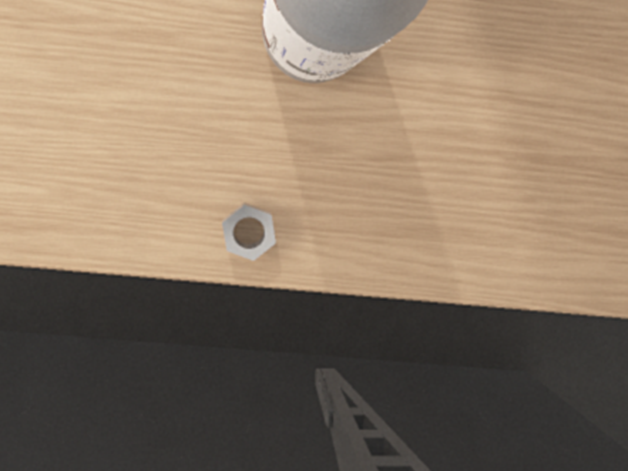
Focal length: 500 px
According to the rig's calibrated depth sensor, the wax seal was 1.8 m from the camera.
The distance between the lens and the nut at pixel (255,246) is 0.32 m.
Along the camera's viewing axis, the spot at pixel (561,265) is 0.37 m out.
